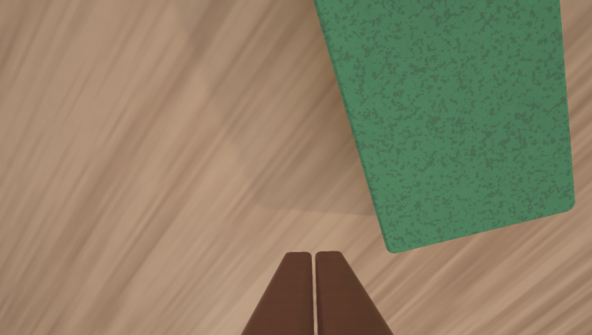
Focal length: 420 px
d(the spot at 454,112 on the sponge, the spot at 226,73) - 77 millimeters
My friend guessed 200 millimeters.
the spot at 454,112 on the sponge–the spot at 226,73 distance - 77 millimeters
